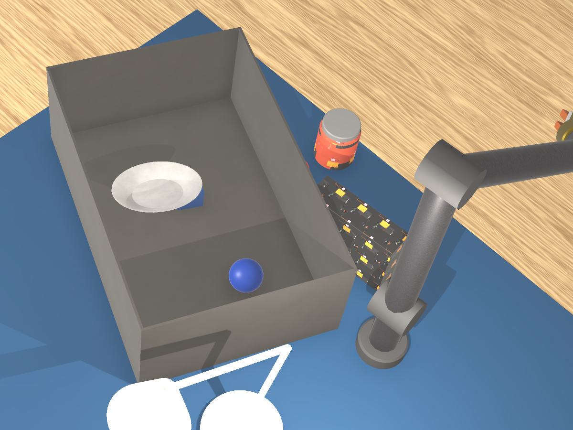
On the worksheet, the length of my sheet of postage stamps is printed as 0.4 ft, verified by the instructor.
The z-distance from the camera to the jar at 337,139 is 7.7 ft.
